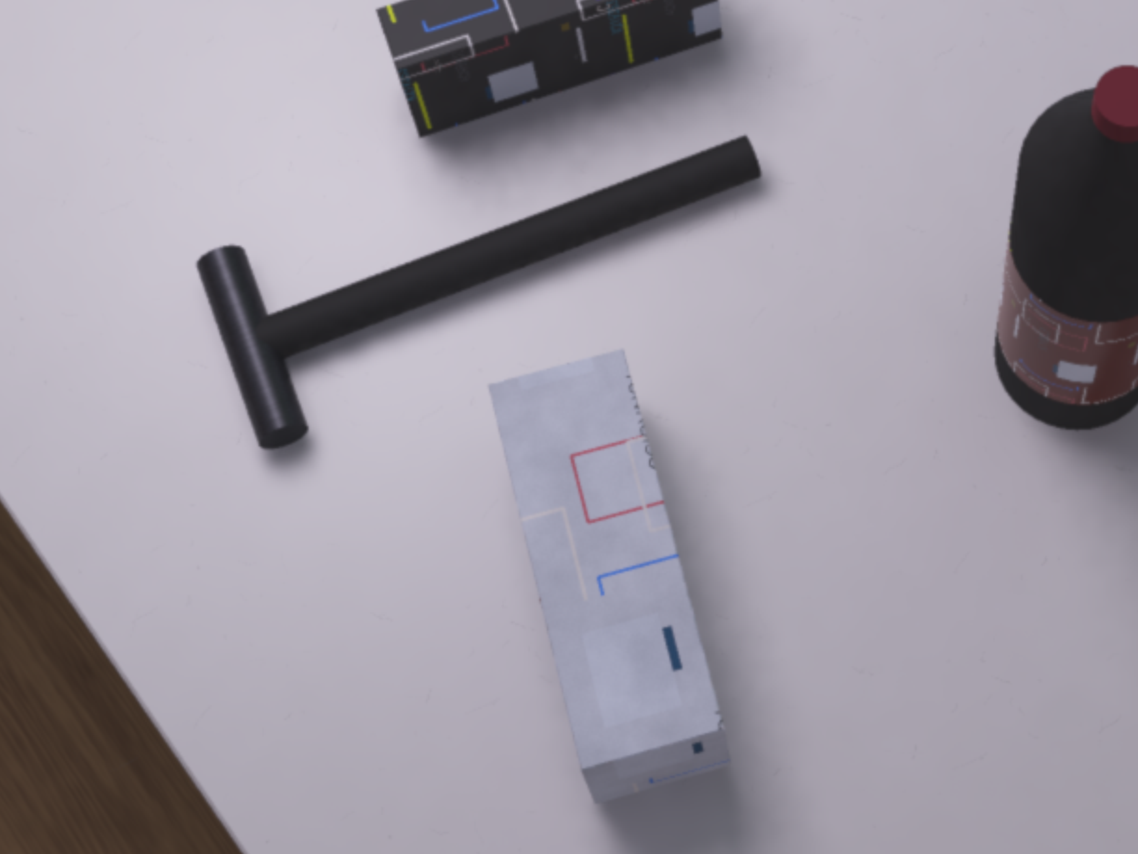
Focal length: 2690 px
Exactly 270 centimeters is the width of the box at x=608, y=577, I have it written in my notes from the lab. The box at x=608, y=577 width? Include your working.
270 centimeters can't be right, so I'll go by the picture.
Distance ≈ 131.1 cm
Endpoints: (540, 594), (677, 558)
Size in pixels = √((677 − 540)² + (594 − 558)²) = 142 px
Actual size = distance × size in pixels / focal length = 131.1 × 142 / 2690 = 6.9 cm
